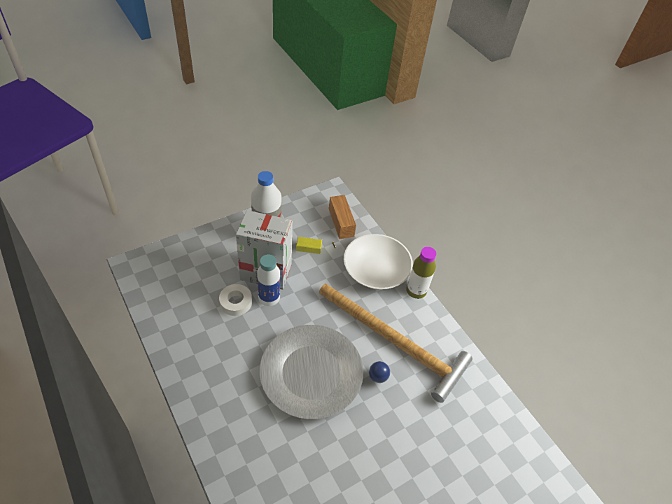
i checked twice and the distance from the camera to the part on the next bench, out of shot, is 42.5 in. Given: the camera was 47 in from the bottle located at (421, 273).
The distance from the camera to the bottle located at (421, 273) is 47 in.
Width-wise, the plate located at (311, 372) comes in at 8 in.
